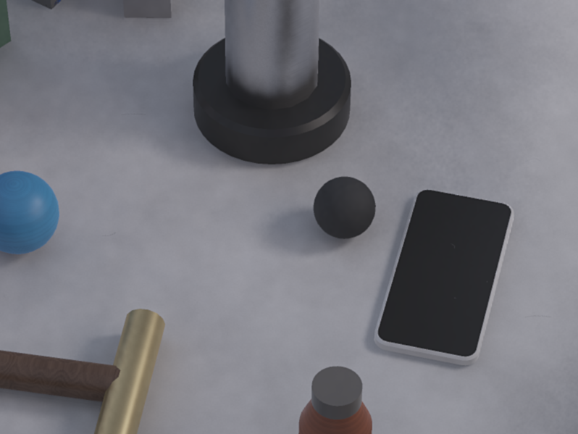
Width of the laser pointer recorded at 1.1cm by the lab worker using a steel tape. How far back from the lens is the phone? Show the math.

True size: about 7.0 cm
Opposite edges: (394, 263), (495, 289)
Size in the image = sqrt((495 - 394)^2 + (289 - 263)^2) = 104 px
Focal length: about 2280 px
Depth = focal length * true size / size in the image = 2280 * 7.0 / 104 = 153.5 cm
